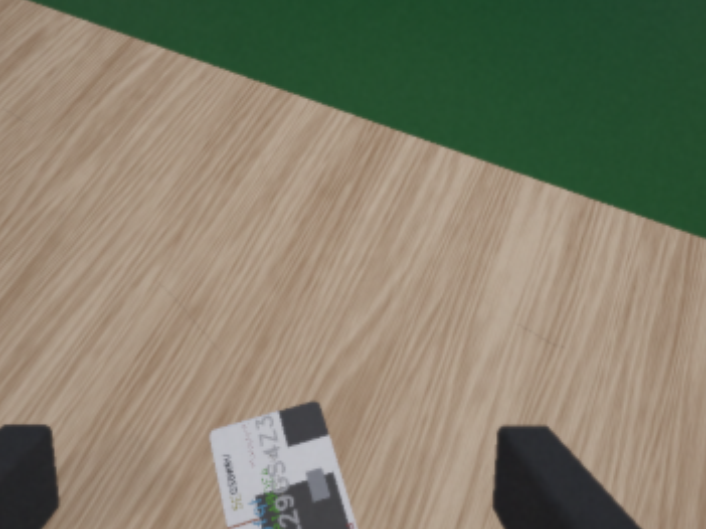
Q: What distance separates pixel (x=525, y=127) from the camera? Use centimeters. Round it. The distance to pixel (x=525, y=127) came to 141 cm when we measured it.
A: 141 cm
